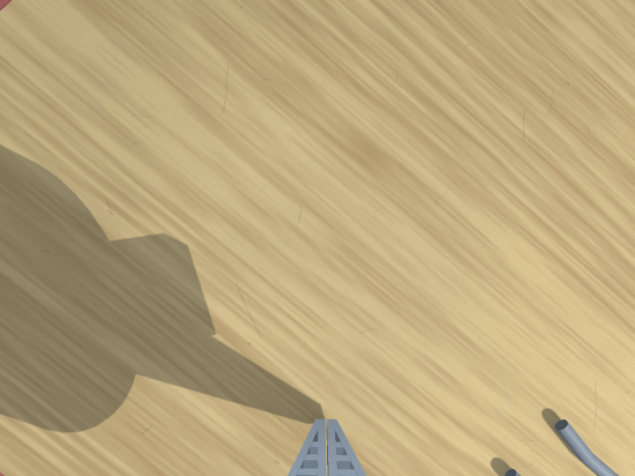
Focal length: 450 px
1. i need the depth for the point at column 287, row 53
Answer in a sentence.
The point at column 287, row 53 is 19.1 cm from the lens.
The distance from the camera to the point at column 287, row 53 is 19.1 cm.
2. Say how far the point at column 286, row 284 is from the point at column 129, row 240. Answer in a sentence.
From the point at column 286, row 284 to the point at column 129, row 240 it is 6.4 cm.
